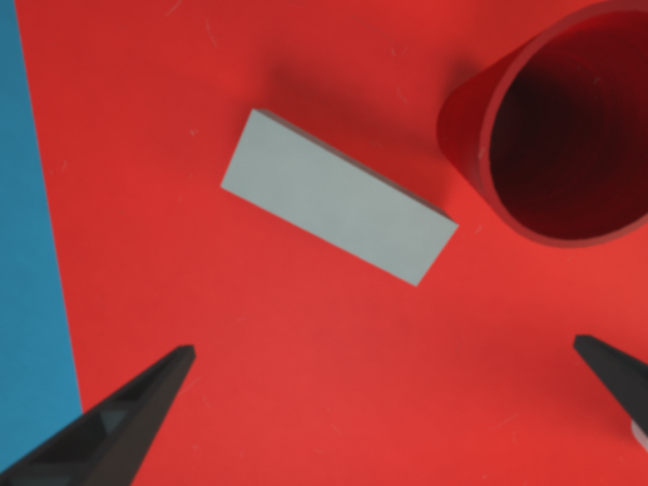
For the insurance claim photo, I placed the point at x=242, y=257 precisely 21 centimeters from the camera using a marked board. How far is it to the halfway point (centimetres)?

10.5 centimeters

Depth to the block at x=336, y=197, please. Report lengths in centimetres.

~16.5 centimeters

